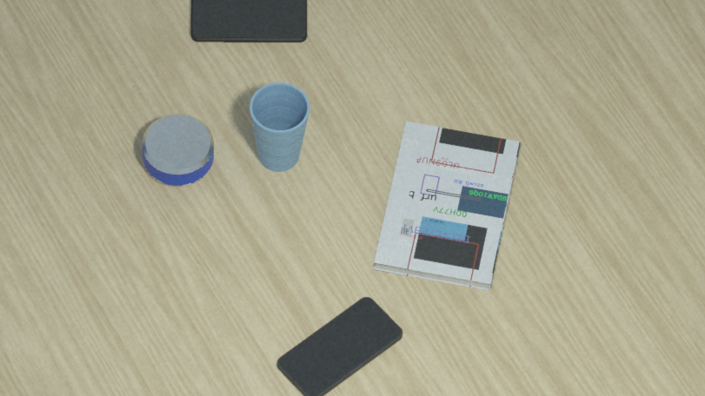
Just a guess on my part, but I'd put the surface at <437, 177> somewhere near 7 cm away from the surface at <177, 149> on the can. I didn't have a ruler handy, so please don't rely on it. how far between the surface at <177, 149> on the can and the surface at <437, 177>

31 cm.

